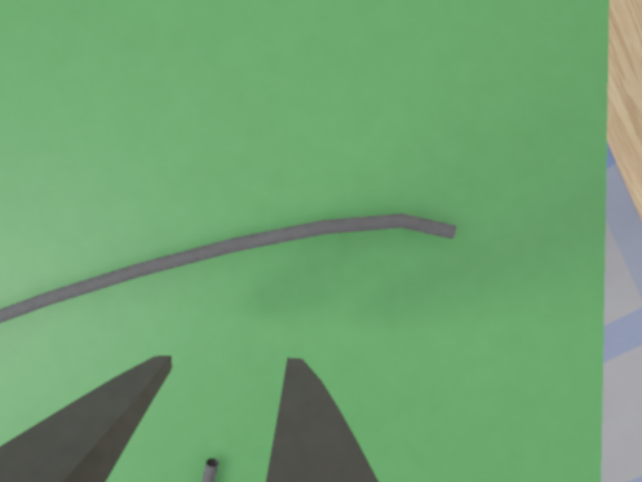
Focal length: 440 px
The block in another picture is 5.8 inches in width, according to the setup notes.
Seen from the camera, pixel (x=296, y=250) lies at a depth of 5.5 inches.
